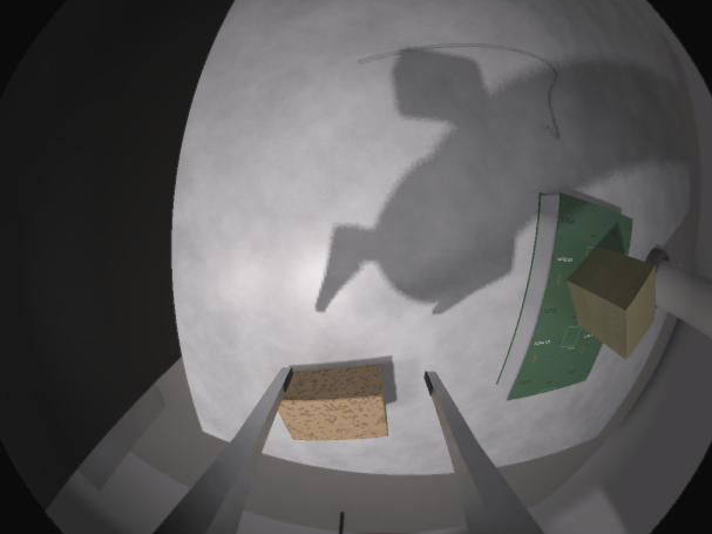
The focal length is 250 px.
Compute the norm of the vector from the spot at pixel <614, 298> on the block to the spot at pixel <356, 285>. Estimated: 7.3 inches.
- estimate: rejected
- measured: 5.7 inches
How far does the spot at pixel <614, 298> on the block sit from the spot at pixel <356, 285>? It's 5.7 inches.
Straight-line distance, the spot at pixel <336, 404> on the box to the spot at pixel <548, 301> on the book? 5.5 inches
